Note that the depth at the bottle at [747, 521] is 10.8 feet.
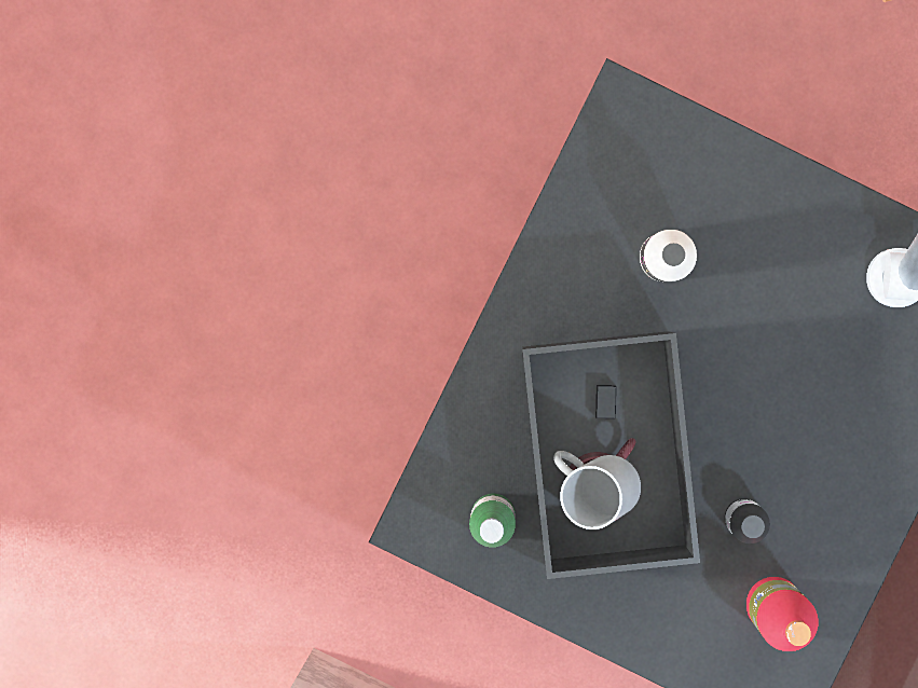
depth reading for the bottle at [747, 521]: 10.8 feet
